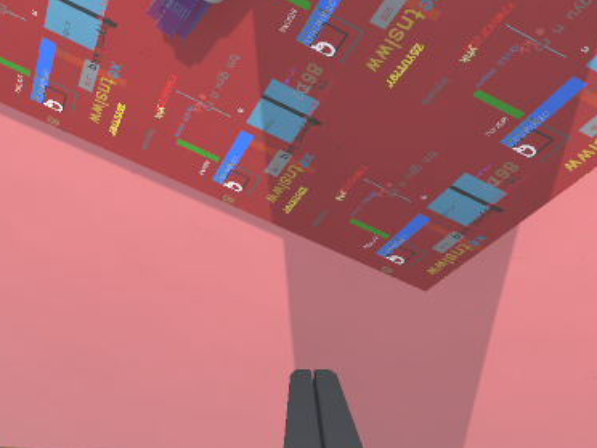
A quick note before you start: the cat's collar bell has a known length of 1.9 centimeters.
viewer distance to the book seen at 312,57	17 centimeters
